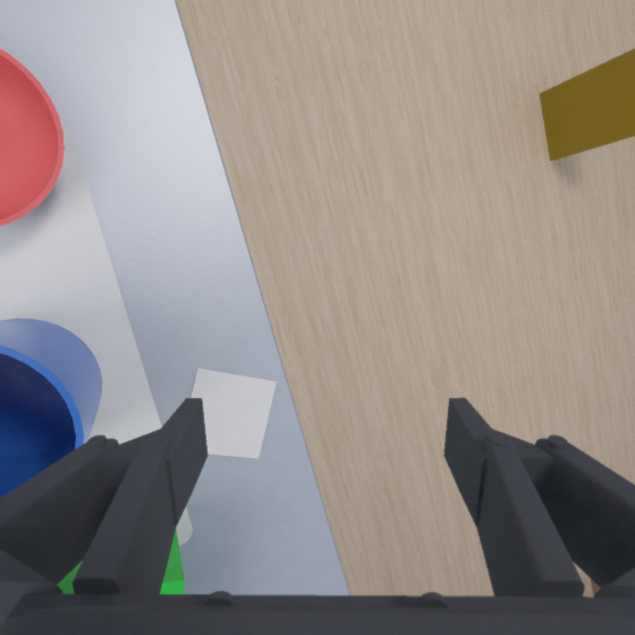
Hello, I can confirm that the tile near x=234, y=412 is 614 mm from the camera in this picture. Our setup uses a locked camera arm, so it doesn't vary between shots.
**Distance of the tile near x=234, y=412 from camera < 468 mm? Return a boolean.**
false

